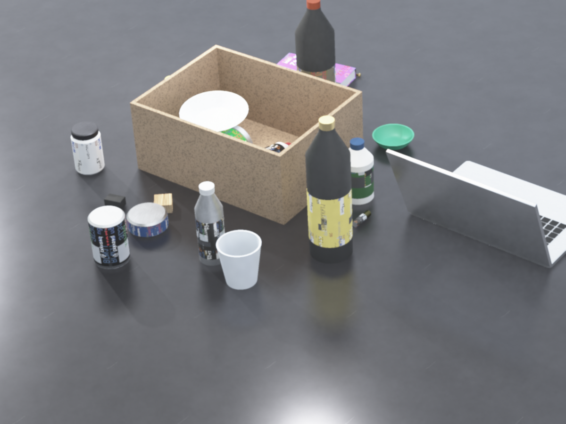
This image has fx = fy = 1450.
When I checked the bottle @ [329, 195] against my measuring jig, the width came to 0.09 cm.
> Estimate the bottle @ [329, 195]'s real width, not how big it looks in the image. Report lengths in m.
About 0.09 m, going by the photo. Is 0.09 cm a typo?
